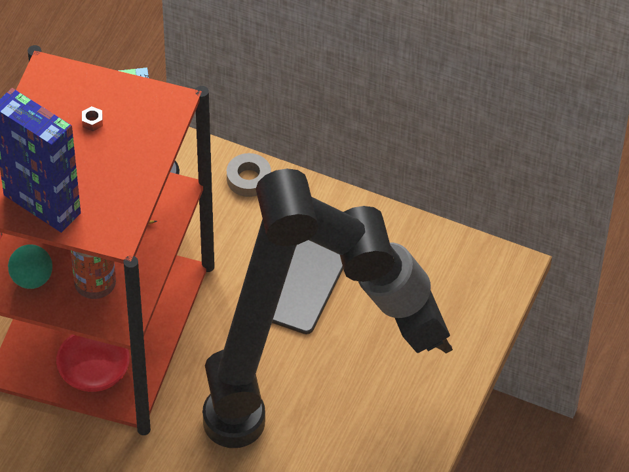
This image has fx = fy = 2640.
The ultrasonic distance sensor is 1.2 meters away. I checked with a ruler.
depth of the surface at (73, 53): 5 meters
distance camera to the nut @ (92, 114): 3.34 meters
